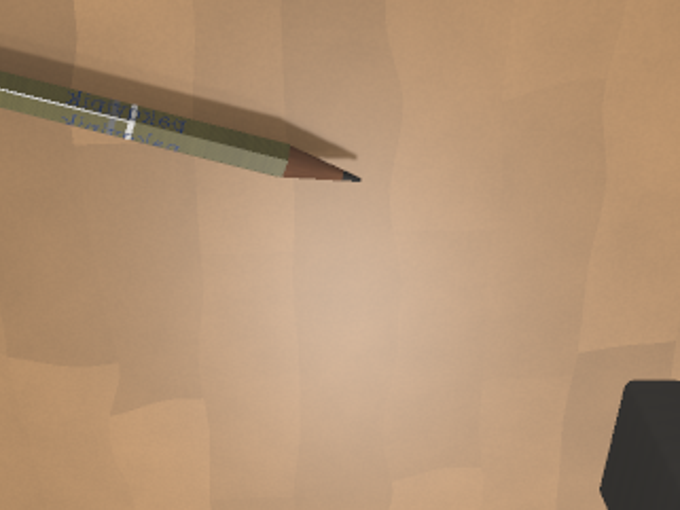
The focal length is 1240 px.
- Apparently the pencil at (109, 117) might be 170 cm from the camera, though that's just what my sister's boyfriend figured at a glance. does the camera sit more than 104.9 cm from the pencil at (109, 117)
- No.
